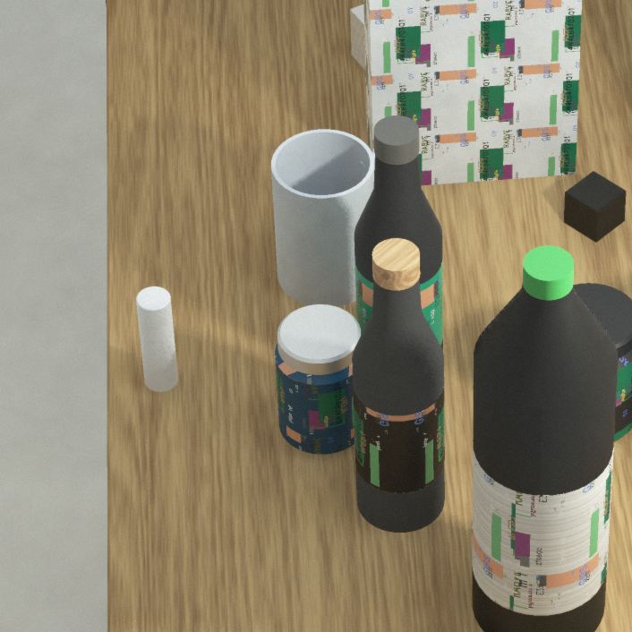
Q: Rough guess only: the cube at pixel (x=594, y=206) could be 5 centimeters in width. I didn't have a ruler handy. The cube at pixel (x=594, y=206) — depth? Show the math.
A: Real size: about 4.7 cm
Edge pixels: (568, 190), (620, 222)
Size in the image = sqrt((620 - 568)^2 + (222 - 190)^2) = 61 px
Focal length: about 3030 px
Depth = focal length * real size / size in the image = 3030 * 4.7 / 61 = 233.5 cm
